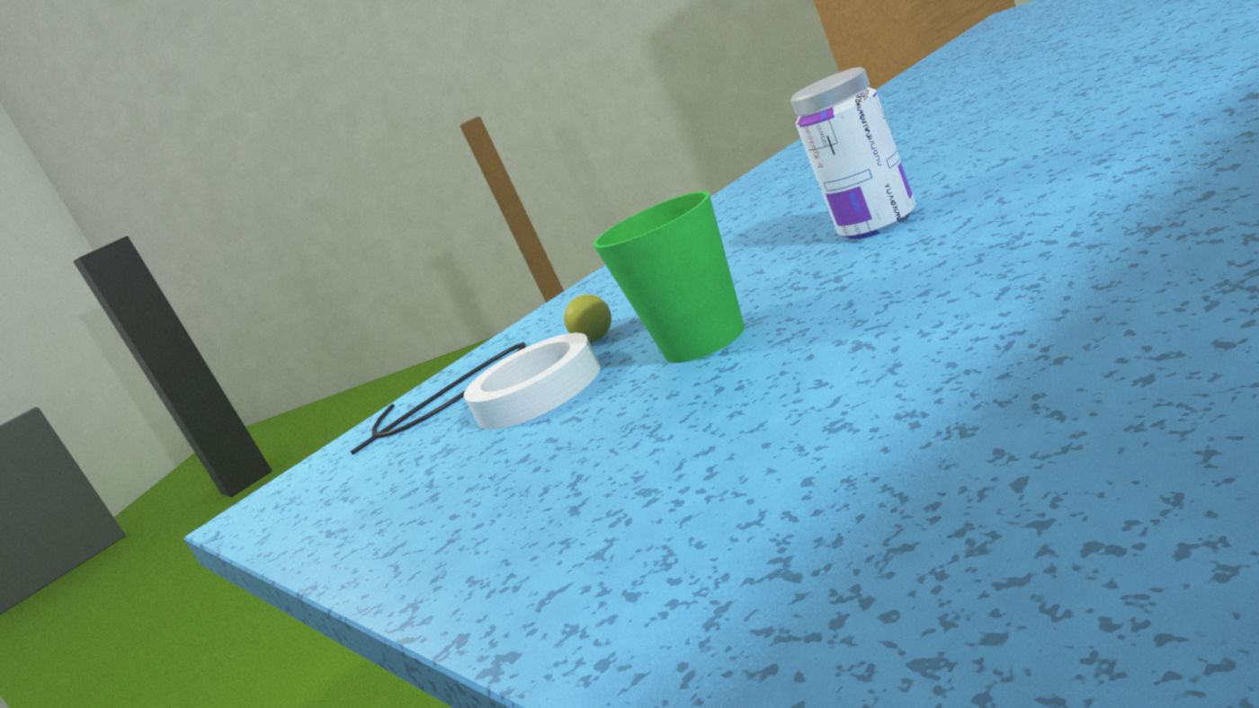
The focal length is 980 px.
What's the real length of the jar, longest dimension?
Estimated 12.2 centimeters.
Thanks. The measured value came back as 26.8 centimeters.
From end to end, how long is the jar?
It's 26.8 centimeters.
